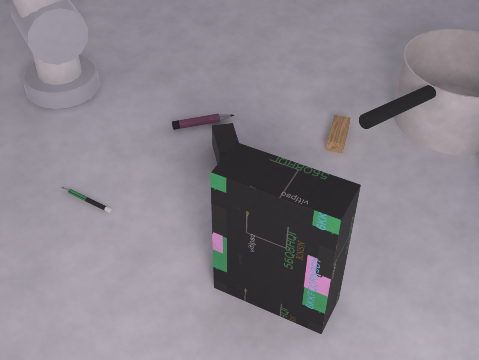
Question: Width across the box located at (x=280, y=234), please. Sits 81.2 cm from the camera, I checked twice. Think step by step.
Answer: Depth = 81.2 cm, as given
Opposite edges: (211, 215), (345, 261)
Size in pixels = sqrt((345 - 211)^2 + (261 - 215)^2) = 142 px
Focal length: about 640 px
Real size = depth * size in pixels / focal length = 81.2 * 142 / 640 = 18.0 cm
